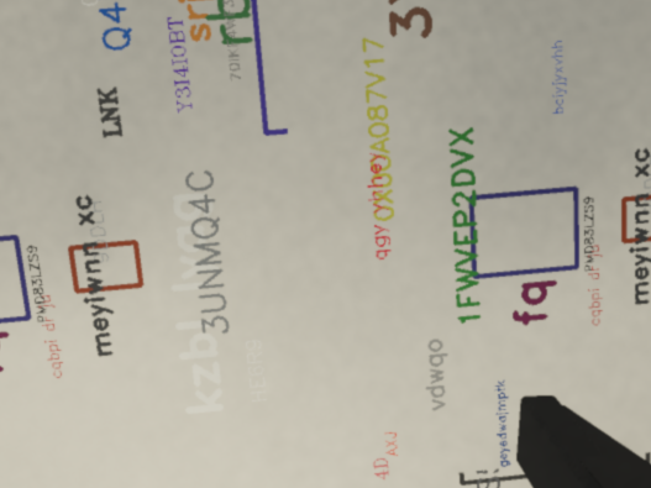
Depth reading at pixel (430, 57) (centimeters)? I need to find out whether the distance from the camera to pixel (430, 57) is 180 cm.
About 16.6 cm.
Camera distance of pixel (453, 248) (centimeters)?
Roughly 17.5 cm from the viewpoint.
